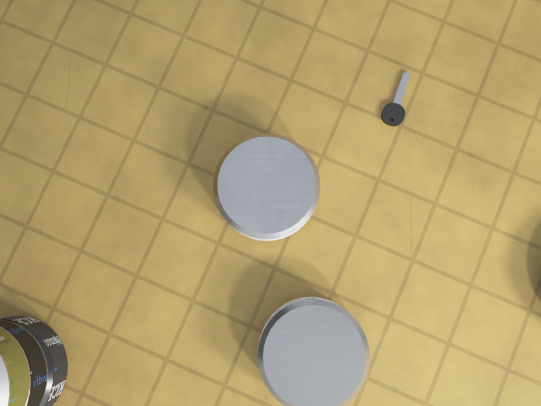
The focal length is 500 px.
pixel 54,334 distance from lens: 0.4 meters
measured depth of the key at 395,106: 0.427 meters
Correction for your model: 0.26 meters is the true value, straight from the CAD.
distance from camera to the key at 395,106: 0.26 meters
